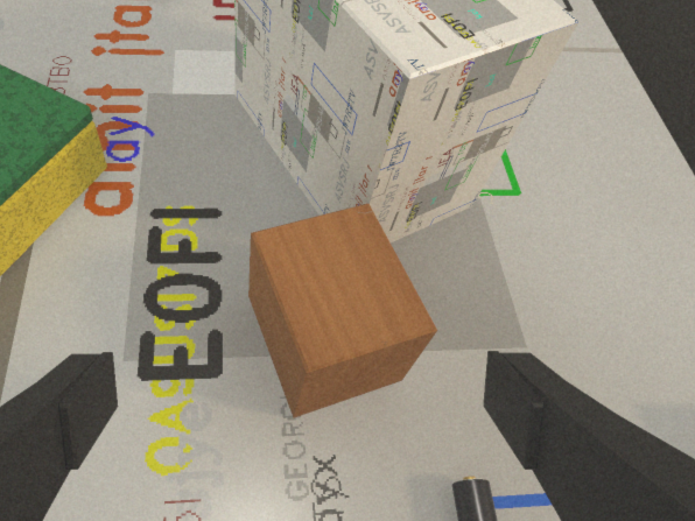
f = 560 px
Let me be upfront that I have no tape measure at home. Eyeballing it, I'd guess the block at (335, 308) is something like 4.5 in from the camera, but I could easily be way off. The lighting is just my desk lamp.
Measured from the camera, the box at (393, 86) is 5.6 in away.
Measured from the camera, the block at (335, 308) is 5.8 in away.
